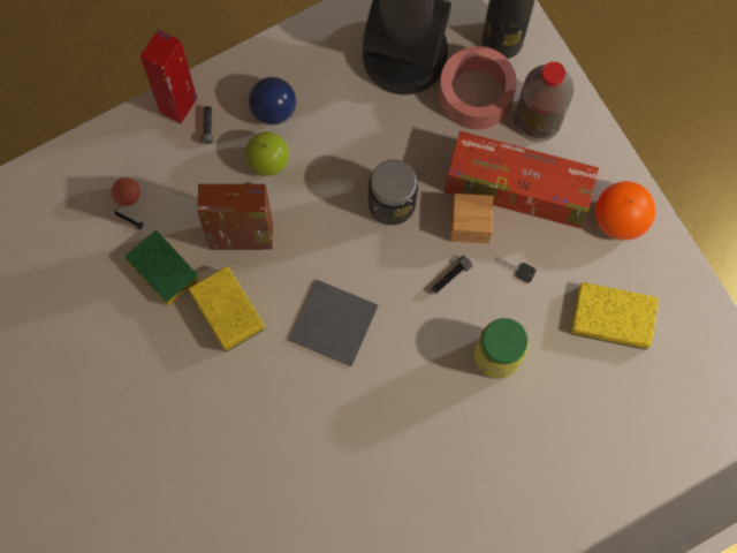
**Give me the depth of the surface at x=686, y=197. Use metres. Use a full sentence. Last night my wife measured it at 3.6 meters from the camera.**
The camera sees the surface at x=686, y=197 at a depth of 3.6 meters.

